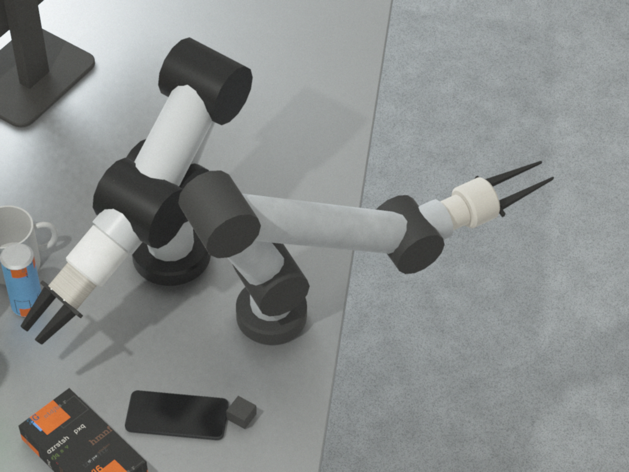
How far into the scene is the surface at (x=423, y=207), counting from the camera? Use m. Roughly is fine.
Roughly 2.6 m.
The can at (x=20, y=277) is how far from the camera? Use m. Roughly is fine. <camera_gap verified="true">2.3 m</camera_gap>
That's given as 2.3 m.
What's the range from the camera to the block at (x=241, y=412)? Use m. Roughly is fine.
That's 2.2 m.
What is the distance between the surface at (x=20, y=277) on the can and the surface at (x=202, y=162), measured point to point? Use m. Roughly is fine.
It comes to 0.4 m.
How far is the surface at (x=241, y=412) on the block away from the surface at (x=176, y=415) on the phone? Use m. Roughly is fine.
Straight line: 0.1 m.
